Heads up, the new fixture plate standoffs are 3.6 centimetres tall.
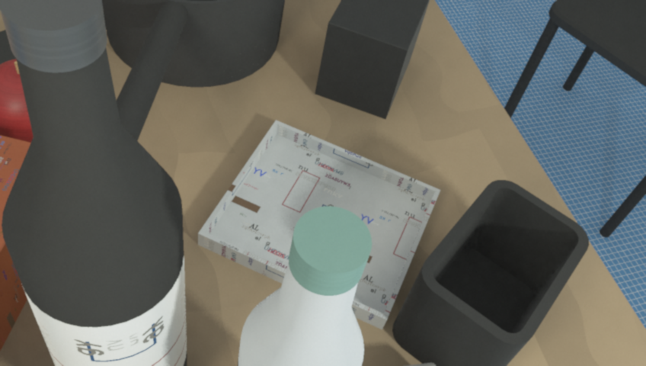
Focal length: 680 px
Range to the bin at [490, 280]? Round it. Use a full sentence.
Relative to the camera, the bin at [490, 280] sits at a depth of 53 centimetres.
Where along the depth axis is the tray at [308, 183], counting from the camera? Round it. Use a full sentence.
Relative to the camera, the tray at [308, 183] sits at a depth of 56 centimetres.
